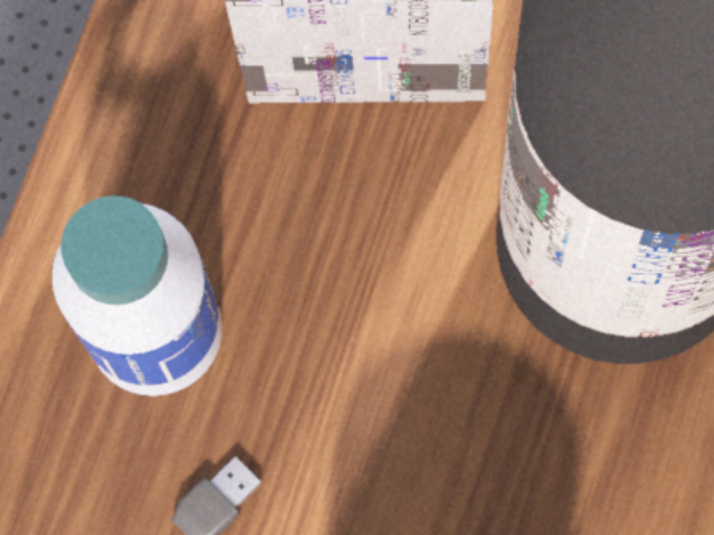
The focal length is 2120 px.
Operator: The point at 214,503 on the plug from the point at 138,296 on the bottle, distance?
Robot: 0.099 meters
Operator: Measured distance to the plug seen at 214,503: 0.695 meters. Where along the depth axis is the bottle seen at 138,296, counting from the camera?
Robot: The depth is 0.626 meters.
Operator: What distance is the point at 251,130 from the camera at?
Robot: That's 0.739 meters.
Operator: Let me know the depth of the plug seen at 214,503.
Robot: That's given as 0.695 meters.
